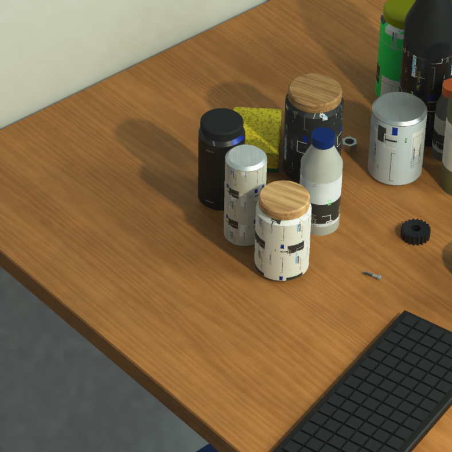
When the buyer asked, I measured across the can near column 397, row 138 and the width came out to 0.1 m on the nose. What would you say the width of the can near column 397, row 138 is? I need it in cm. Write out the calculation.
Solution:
Actual span = 10.0 cm (your figure)
No estimate is needed, so the answer is 10.0 cm.
